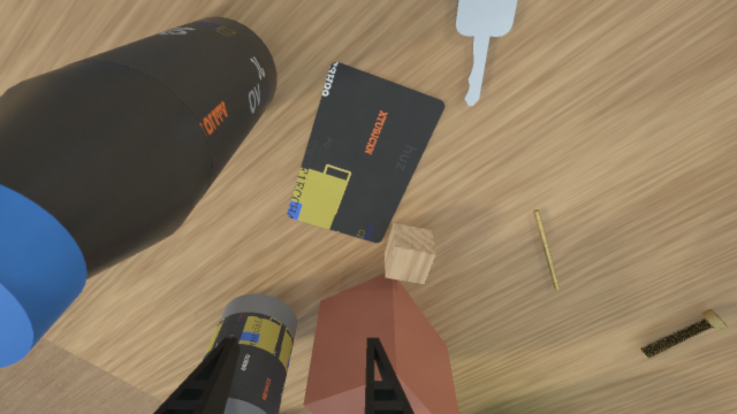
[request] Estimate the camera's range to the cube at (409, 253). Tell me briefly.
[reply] Estimated at 196 mm.
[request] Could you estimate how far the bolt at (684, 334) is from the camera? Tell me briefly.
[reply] 245 mm.
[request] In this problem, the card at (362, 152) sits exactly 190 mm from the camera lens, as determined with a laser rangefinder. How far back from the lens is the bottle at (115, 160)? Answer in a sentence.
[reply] The depth is 76 mm.
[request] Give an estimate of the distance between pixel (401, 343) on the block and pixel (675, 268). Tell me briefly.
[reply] 169 mm
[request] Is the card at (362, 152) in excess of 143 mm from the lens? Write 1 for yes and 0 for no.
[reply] 1
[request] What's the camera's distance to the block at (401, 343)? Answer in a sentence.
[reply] The camera is 195 mm from the block at (401, 343).
